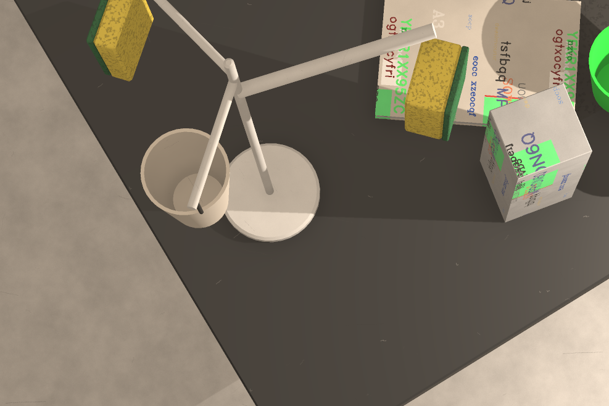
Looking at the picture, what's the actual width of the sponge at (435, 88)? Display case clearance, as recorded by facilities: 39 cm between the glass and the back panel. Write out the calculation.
Depth ~ 144.0 cm
Opposite edges: (410, 81), (460, 95)
Span in the image = sqrt((460 - 410)**2 + (95 - 81)**2) = 52 px
Focal length ~ 1750 px
Physical span = depth * span in the image / focal length = 144.0 * 52 / 1750 = 4.3 cm
